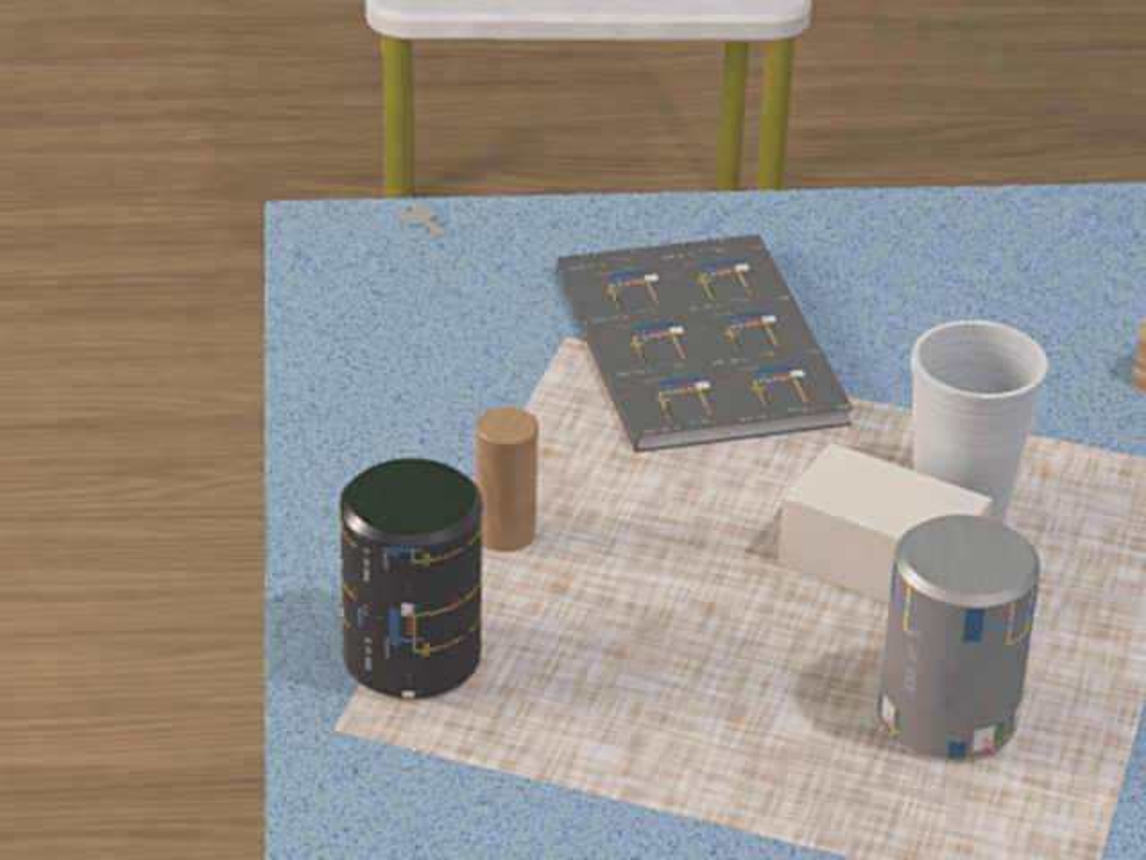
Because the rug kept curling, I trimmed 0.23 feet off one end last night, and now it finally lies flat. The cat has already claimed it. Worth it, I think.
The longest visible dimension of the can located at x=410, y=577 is 0.4 feet.
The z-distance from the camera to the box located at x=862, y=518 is 5.6 feet.
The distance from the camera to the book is 6.2 feet.
